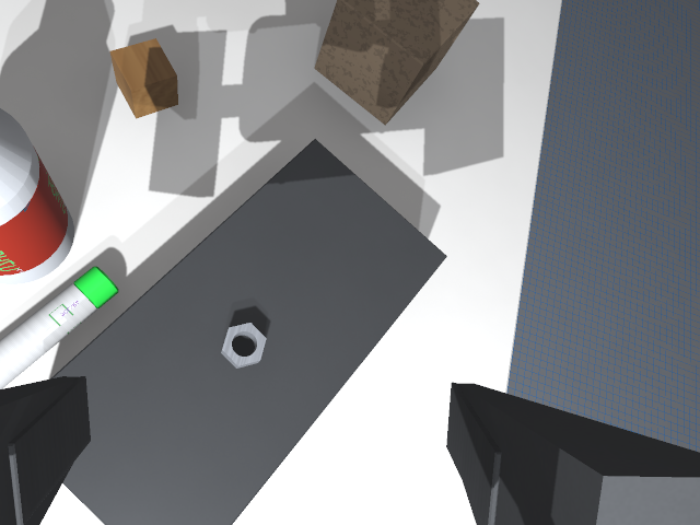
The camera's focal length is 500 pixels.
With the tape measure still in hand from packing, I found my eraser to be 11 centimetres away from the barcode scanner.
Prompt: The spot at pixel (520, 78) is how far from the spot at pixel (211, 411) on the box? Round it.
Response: around 31 centimetres

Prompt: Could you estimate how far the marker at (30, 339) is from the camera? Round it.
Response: around 21 centimetres

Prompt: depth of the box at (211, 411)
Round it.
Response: around 20 centimetres

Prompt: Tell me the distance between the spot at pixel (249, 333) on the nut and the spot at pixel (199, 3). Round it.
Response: around 23 centimetres

